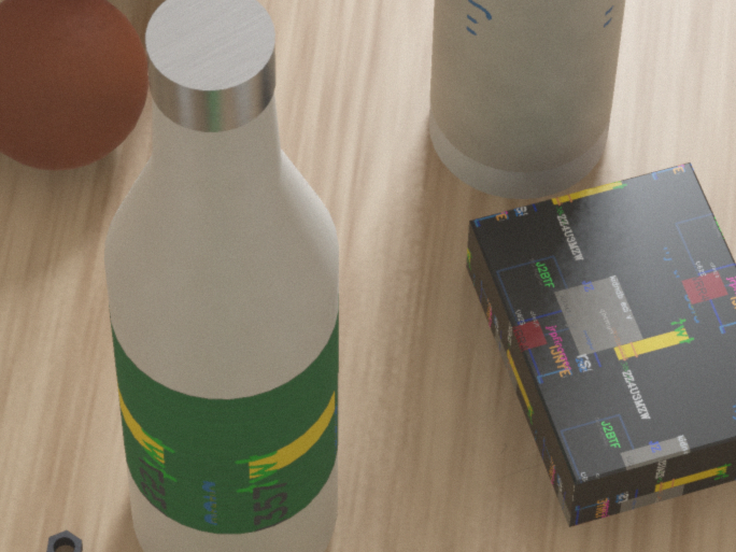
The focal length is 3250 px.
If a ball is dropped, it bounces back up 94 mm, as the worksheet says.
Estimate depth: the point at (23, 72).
About 963 mm.
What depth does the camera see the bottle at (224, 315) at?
About 805 mm.
